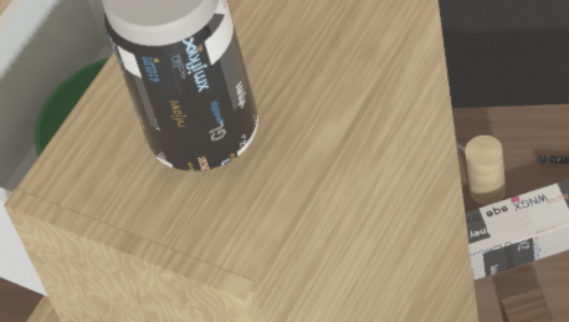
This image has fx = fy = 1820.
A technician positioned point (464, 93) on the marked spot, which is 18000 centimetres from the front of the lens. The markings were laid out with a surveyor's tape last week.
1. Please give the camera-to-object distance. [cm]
I think there's been a mix-up: it looks like 188.2 centimetres, not 18000 centimetres.
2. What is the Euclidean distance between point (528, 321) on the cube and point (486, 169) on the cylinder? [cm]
13.7 centimetres.
